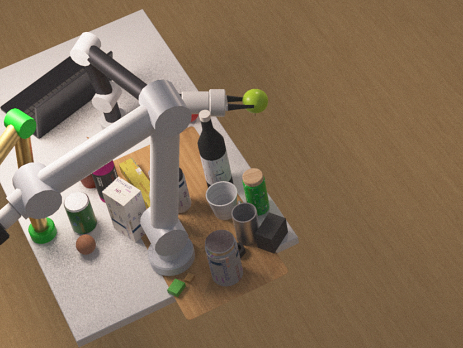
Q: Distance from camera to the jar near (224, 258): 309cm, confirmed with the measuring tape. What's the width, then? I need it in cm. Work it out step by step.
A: Depth ≈ 309.0 cm, as given
Edge pixels: (208, 261), (238, 254)
Span in the image = √((238 − 208)² + (261 − 254)²) = 31 px
Focal length ≈ 1260 px
Real span = depth × span in the image / focal length = 309.0 × 31 / 1260 = 7.6 cm
